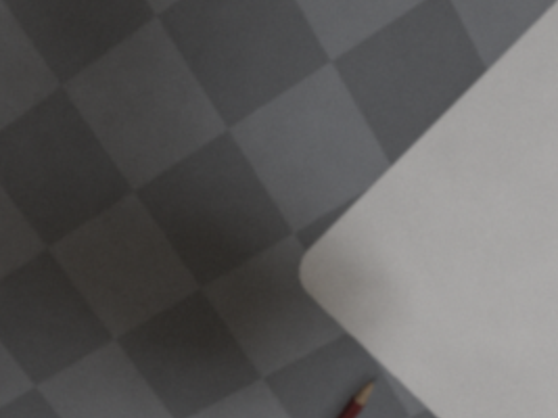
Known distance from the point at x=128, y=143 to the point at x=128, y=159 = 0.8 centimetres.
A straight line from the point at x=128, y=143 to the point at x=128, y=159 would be 0.8 centimetres long.
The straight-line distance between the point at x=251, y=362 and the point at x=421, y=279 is 10 centimetres.
